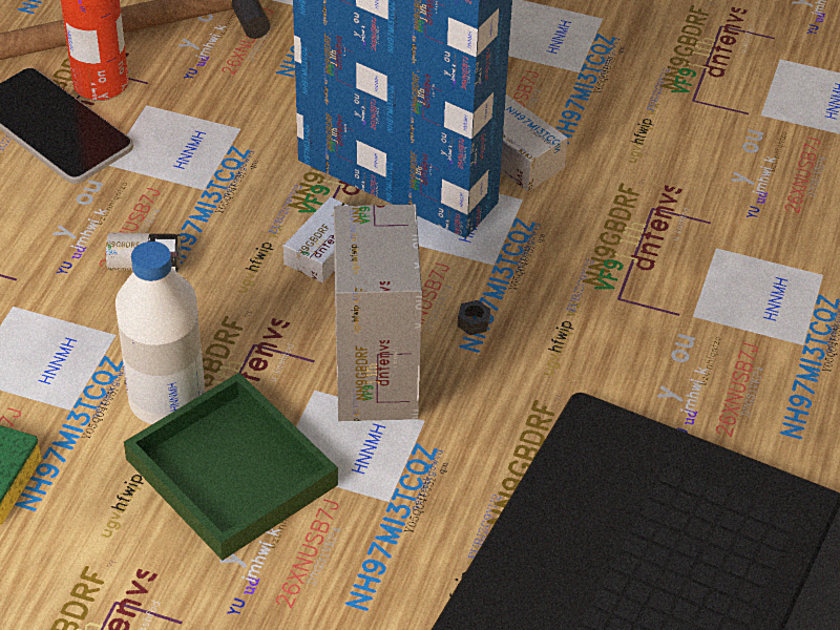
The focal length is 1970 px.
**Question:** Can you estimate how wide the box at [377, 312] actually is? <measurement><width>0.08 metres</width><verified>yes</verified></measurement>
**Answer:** 0.08 metres wide.

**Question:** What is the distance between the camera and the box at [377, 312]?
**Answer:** The camera is 1.85 metres from the box at [377, 312].

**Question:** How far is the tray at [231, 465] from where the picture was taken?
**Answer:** That's 1.92 metres.

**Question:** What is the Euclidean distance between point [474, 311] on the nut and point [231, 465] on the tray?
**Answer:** I get 0.32 metres.

